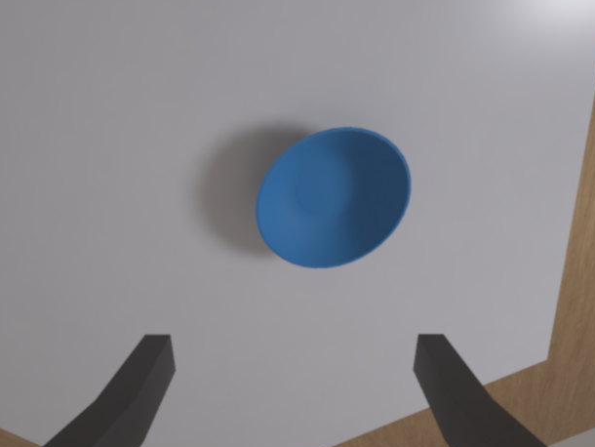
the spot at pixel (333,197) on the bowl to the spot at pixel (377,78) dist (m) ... 0.122
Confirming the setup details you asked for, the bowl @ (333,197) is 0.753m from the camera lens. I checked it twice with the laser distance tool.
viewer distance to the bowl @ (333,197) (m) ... 0.753
